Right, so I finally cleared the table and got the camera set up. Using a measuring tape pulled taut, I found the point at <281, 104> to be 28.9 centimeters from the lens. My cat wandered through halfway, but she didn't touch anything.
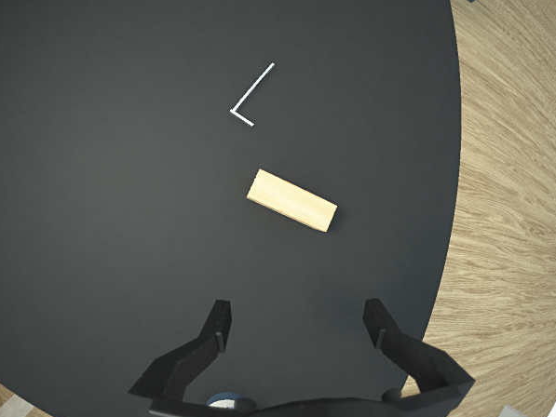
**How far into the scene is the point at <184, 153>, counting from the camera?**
roughly 27.4 centimeters

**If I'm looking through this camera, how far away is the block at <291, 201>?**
roughly 24.8 centimeters

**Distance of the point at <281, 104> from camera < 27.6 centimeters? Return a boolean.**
false

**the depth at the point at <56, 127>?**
roughly 24.8 centimeters

